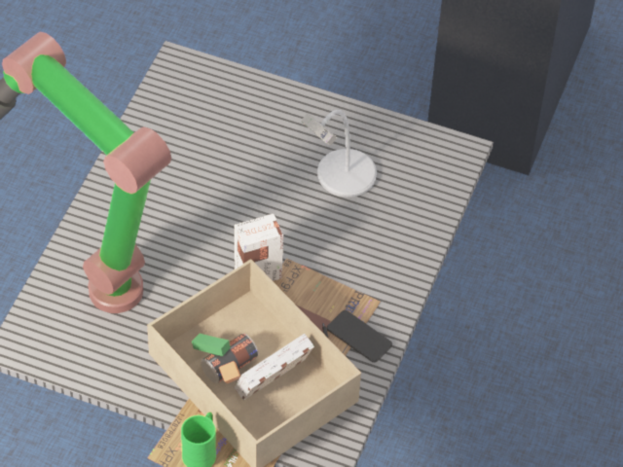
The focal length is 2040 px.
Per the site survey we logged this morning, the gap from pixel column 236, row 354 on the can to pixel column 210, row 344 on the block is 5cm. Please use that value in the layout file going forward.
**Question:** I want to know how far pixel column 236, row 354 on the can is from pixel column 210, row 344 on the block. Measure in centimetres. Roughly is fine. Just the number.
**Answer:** 5

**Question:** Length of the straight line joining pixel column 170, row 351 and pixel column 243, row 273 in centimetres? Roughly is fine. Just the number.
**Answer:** 23

